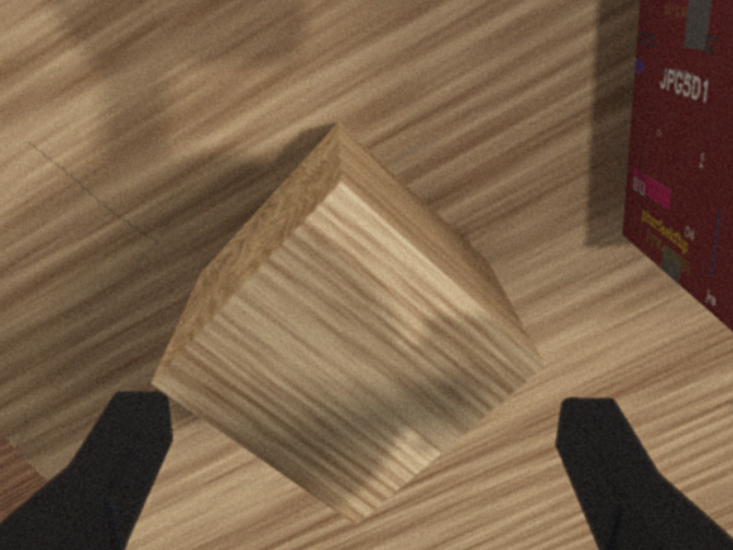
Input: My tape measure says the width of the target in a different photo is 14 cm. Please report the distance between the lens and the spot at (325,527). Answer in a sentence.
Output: It's about 22.6 cm away.
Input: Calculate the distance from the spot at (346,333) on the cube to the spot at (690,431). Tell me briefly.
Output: 14.2 cm
